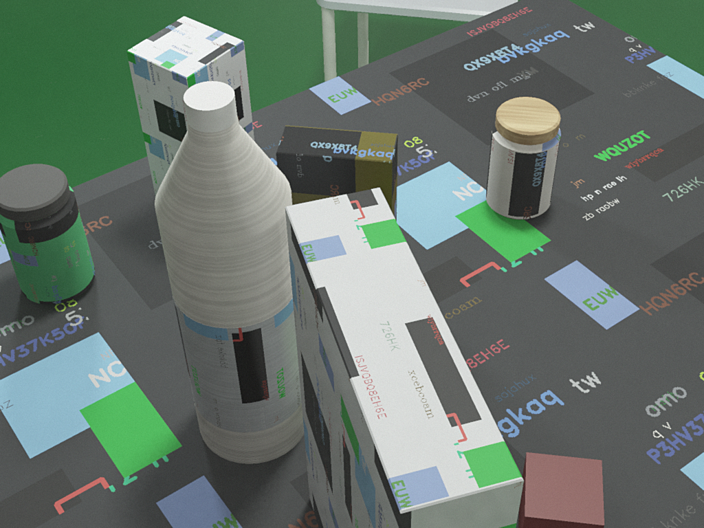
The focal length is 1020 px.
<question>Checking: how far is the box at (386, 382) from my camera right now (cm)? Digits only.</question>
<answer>47</answer>
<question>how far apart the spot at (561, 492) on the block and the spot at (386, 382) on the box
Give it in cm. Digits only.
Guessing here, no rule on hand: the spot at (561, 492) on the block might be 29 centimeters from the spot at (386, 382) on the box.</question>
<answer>28</answer>
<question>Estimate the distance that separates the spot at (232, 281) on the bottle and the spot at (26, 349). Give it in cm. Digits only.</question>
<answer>31</answer>
